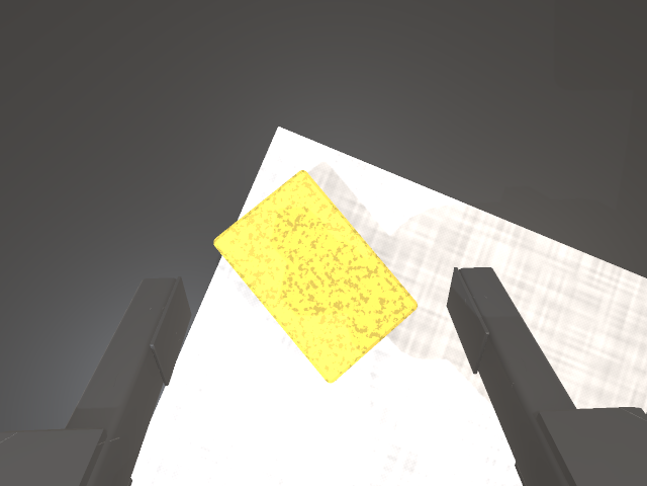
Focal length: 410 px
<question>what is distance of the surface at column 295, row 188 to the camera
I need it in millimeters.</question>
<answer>About 223 millimeters.</answer>
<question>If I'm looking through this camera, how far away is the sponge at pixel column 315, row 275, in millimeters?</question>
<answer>About 219 millimeters.</answer>
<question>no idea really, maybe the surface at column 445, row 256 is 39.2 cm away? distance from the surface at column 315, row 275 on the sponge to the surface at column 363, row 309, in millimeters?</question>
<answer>About 31 millimeters.</answer>
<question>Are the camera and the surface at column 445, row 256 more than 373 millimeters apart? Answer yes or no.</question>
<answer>No.</answer>
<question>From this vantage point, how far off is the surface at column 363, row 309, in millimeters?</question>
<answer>About 219 millimeters.</answer>
